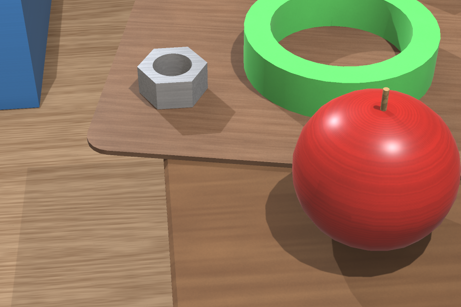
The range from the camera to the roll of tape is 50 cm.
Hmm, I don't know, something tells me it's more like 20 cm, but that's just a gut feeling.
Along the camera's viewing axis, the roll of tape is 50 cm out.
